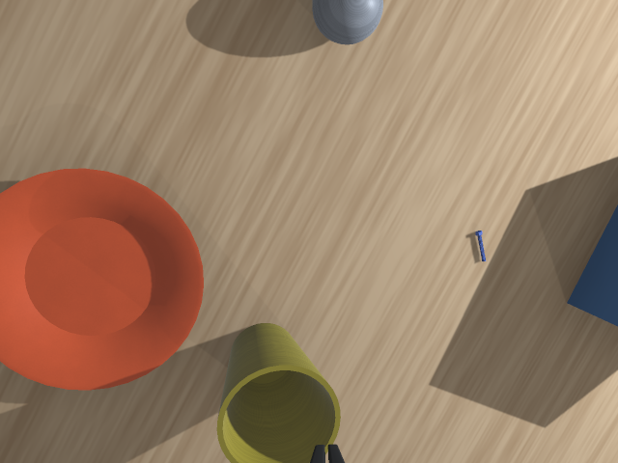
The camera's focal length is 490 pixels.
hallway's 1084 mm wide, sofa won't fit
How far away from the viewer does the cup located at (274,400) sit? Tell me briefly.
Looks like 327 mm.
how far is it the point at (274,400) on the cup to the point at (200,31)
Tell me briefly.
approx 243 mm
